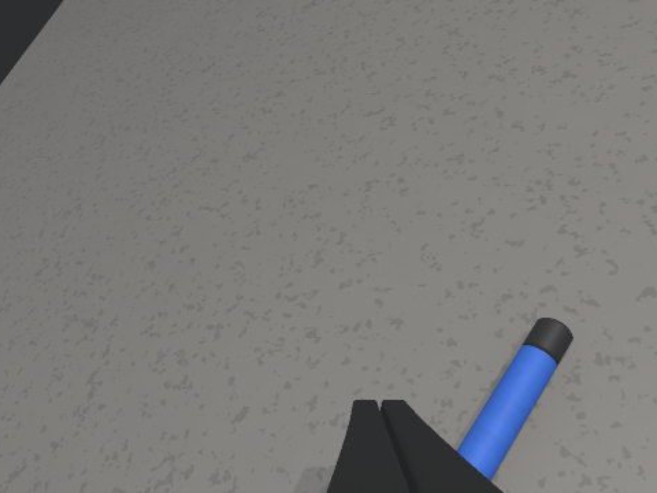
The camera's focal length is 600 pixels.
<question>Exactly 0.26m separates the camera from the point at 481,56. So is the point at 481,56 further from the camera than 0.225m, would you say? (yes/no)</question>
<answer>Yes.</answer>
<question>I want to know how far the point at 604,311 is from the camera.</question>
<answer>Depth: 0.162m.</answer>
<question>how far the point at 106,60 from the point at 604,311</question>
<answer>Straight line: 0.392m.</answer>
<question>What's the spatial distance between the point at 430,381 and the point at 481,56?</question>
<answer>It comes to 0.156m.</answer>
